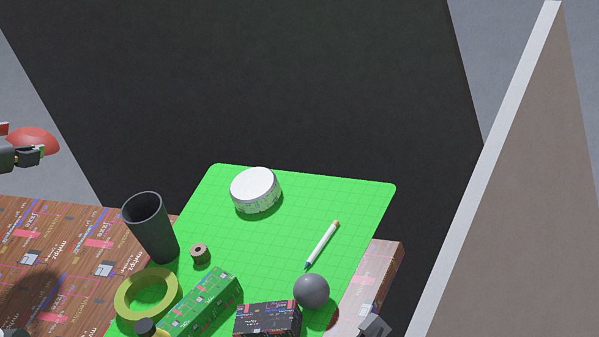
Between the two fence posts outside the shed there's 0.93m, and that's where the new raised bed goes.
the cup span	0.13m
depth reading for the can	2.03m
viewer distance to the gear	1.98m
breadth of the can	0.08m
